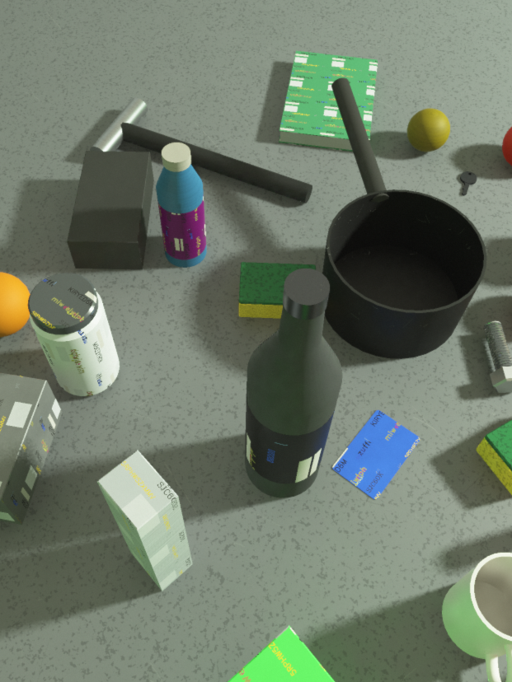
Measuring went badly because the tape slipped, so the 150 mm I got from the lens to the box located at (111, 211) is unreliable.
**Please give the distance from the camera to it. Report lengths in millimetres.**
About 814 mm

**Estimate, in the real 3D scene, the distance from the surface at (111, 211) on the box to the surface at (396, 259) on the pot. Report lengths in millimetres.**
About 350 mm

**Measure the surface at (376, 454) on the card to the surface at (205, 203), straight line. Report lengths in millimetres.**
About 396 mm

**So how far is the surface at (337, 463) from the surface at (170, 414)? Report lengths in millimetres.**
About 182 mm

